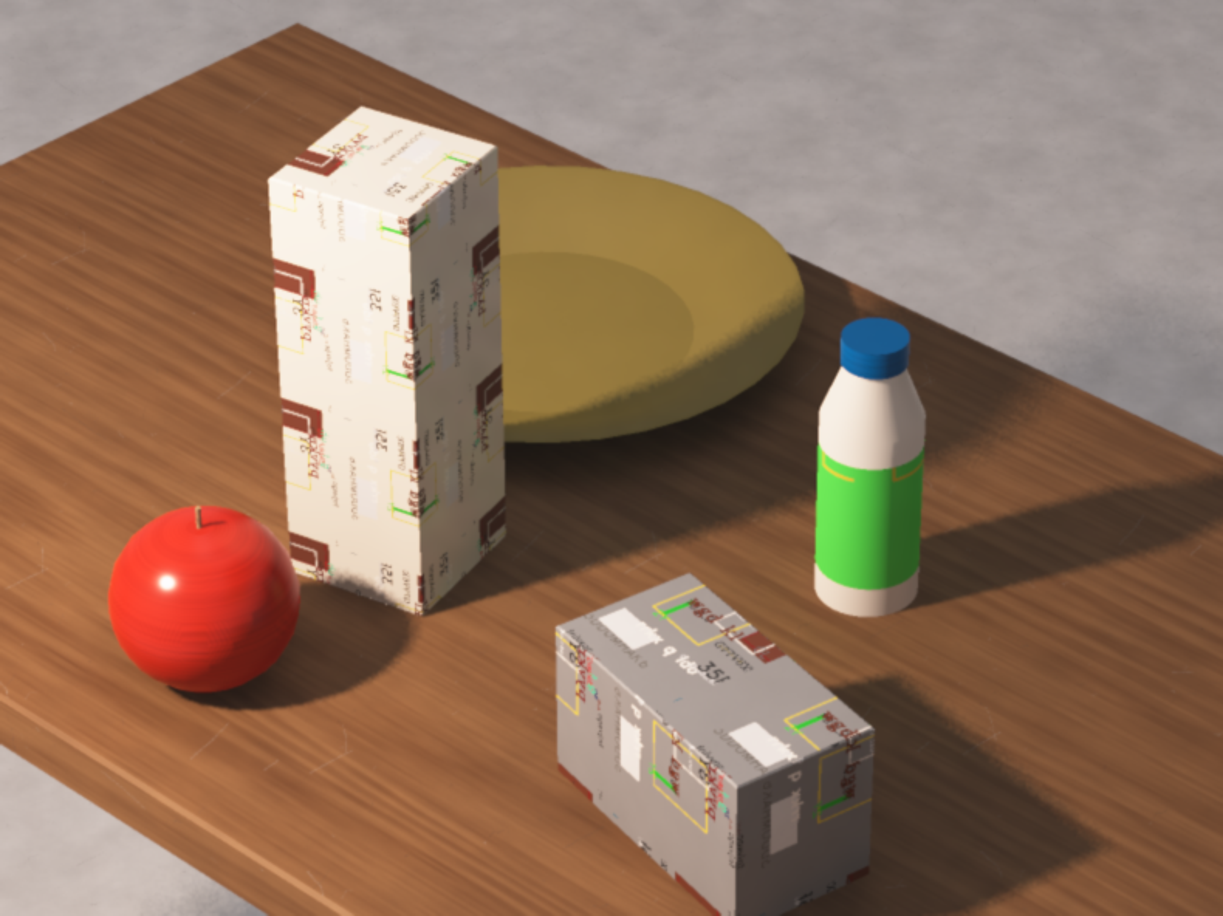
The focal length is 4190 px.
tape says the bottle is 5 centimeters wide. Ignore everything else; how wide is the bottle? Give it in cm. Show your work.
Actual span = 5.0 cm, as given
Answer: 5.0 cm
